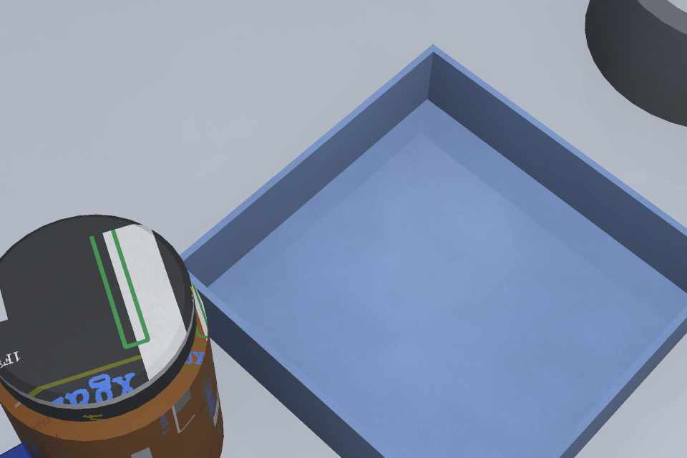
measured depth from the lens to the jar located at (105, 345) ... 0.31 metres
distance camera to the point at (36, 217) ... 0.445 metres
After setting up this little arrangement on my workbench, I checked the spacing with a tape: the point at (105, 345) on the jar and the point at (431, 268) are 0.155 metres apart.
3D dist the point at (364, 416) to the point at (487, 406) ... 0.041 metres
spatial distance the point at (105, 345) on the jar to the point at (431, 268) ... 0.155 metres
